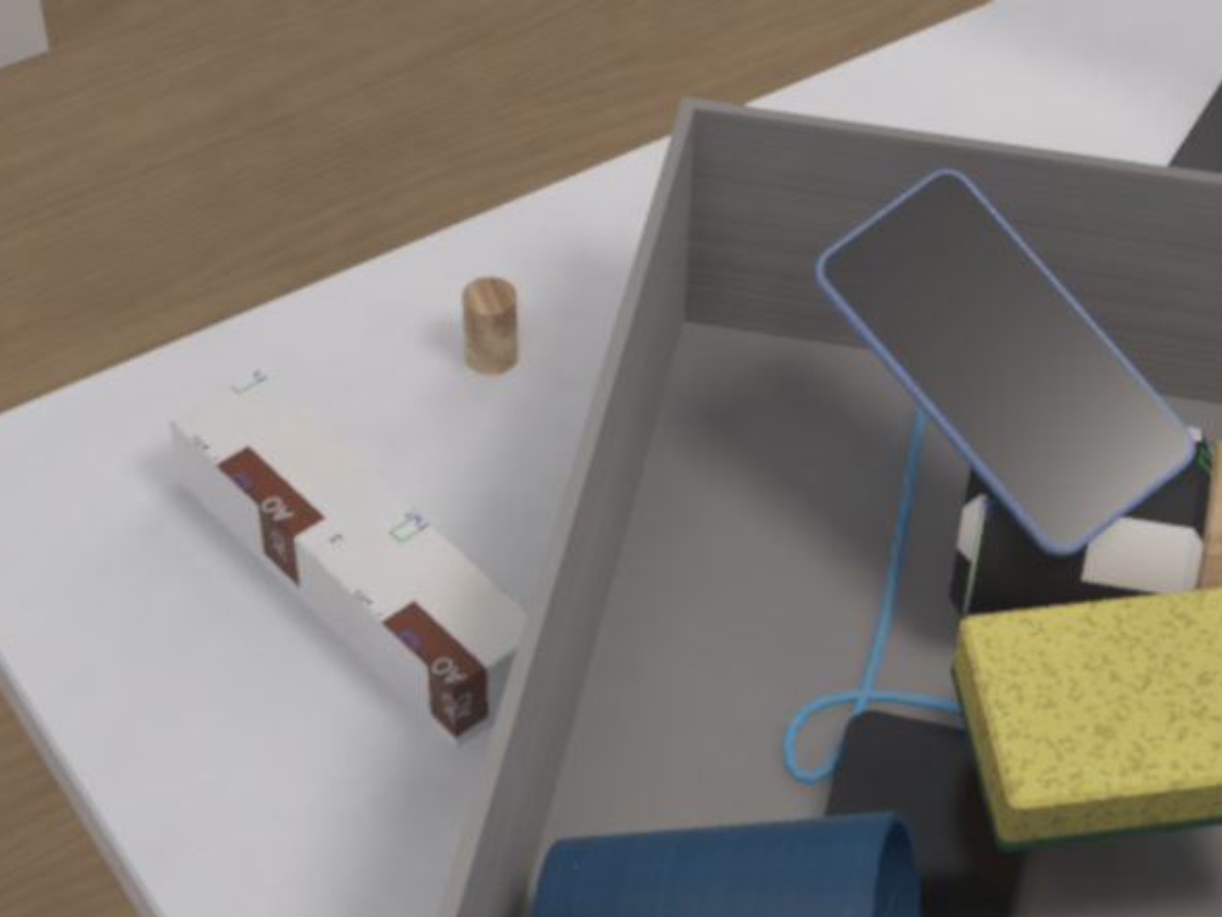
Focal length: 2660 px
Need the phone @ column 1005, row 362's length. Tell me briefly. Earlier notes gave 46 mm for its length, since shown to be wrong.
About 143 mm.
